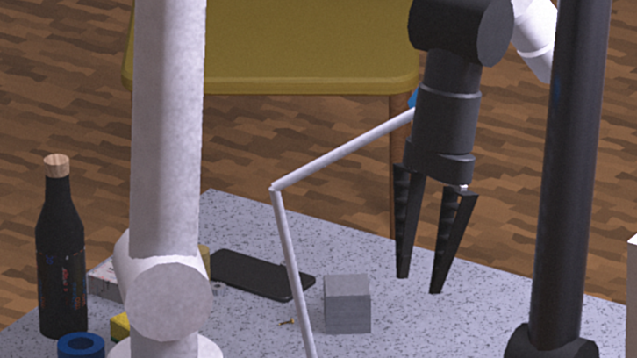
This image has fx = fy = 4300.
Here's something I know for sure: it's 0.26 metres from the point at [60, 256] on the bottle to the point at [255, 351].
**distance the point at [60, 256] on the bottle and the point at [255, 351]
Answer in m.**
0.26

